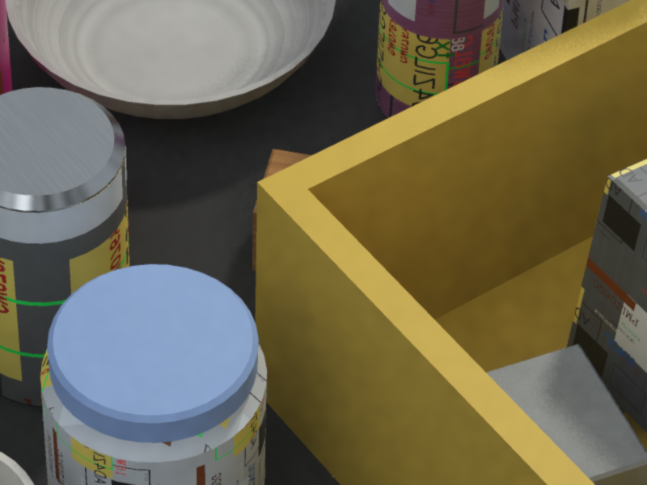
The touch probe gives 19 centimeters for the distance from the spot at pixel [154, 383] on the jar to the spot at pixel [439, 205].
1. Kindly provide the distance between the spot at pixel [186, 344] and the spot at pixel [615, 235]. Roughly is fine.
21 centimeters
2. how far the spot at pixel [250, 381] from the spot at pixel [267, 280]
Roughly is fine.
I get 9 centimeters.
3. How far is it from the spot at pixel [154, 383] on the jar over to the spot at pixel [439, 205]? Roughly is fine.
From what you told me, 19 centimeters.
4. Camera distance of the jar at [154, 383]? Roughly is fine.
The depth is 115 centimeters.
